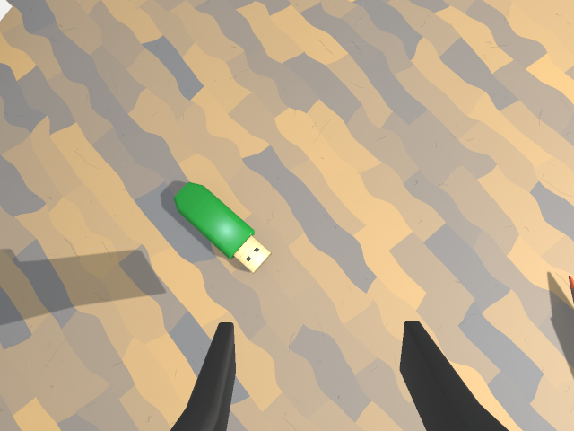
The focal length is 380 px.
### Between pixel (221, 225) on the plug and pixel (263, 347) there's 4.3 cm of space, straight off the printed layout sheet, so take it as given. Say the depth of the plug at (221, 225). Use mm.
129 mm.

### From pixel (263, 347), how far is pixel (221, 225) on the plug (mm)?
43 mm.

